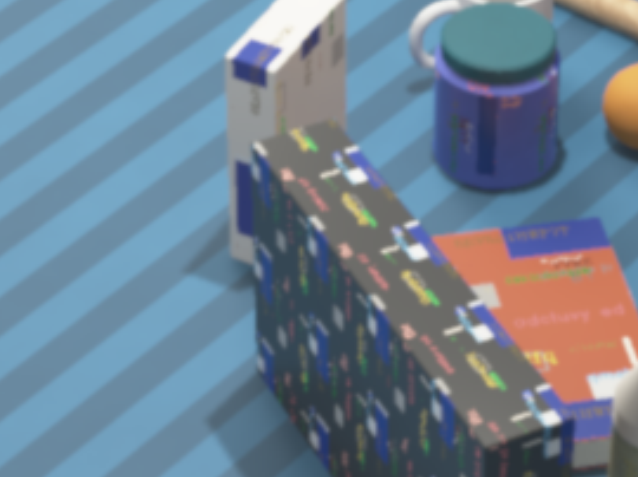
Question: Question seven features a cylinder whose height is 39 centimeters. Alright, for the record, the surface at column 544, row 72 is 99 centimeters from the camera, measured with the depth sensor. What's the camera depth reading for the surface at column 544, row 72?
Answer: 99 centimeters.

